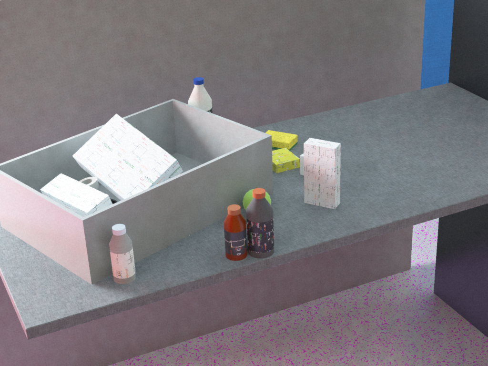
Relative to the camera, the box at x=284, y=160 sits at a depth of 250 cm.
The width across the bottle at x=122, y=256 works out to 5 cm.
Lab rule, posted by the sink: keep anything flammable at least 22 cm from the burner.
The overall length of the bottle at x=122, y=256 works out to 14 cm.
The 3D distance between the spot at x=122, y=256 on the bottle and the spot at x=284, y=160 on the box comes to 68 cm.
